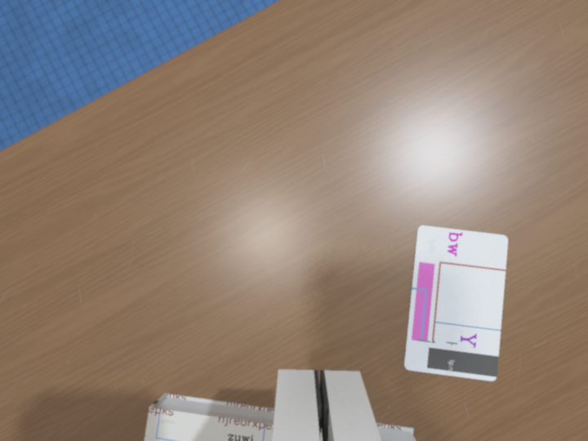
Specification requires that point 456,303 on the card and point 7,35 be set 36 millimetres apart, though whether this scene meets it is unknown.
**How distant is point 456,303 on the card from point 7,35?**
about 1269 millimetres

